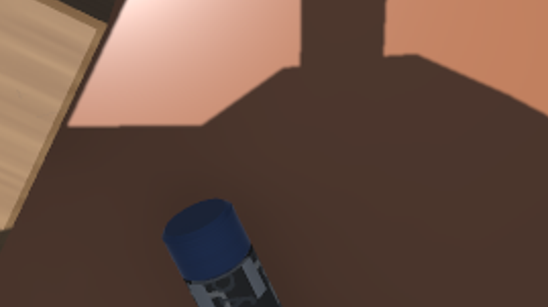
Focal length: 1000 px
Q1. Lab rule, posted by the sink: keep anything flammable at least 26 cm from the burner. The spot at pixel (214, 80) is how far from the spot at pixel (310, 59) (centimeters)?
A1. 1.8 cm

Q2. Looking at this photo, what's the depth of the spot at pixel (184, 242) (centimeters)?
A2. 18.3 cm

